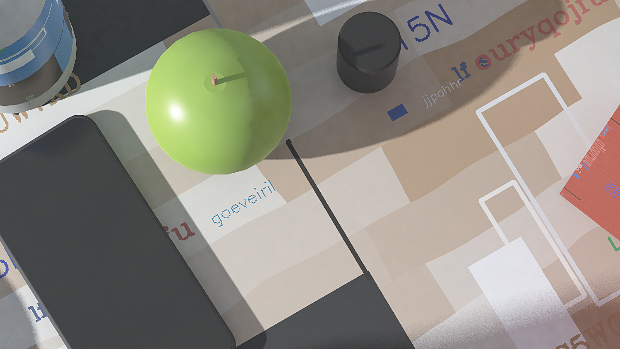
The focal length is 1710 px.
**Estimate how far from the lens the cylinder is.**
Roughly 32.7 in from the viewpoint.

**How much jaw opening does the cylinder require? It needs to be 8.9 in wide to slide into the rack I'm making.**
About 1.2 in across.

